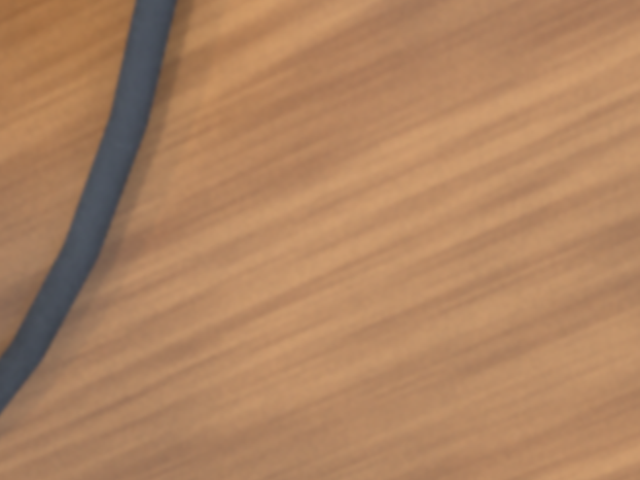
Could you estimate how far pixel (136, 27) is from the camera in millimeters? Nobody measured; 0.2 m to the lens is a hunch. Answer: It's about 166 mm away.
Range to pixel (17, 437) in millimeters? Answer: Its depth is about 189 mm.
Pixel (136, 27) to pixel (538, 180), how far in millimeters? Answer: Just about 61 mm.
